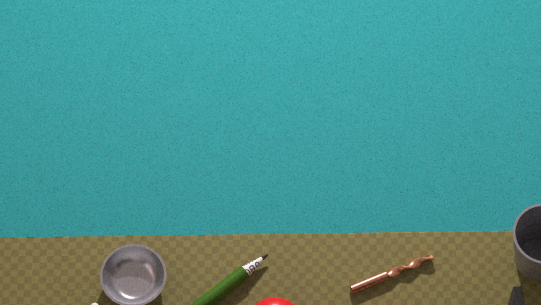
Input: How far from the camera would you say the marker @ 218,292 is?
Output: ~2.38 m
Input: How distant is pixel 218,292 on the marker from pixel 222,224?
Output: ~0.78 m
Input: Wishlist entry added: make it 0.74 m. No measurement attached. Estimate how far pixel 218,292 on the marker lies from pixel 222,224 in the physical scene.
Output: ~0.78 m
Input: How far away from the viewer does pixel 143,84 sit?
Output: ~3.25 m
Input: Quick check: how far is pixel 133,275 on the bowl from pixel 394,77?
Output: ~0.96 m
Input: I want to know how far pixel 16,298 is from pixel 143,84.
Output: ~0.9 m
